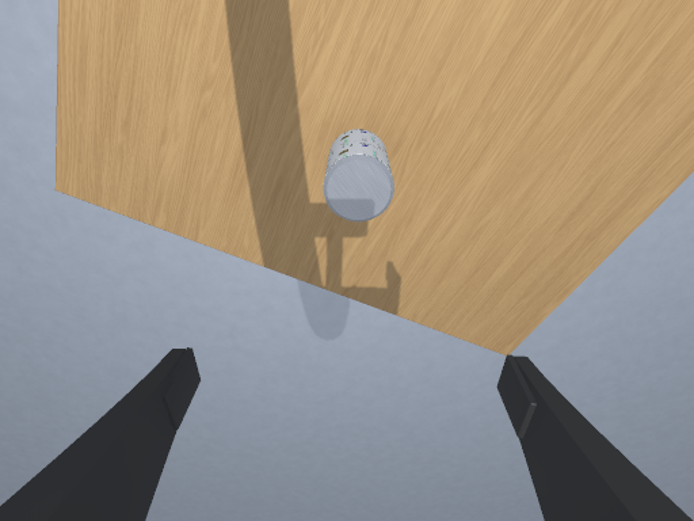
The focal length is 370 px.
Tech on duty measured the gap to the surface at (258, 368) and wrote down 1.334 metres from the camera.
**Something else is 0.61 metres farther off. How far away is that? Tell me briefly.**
That would be 1.944 metres.

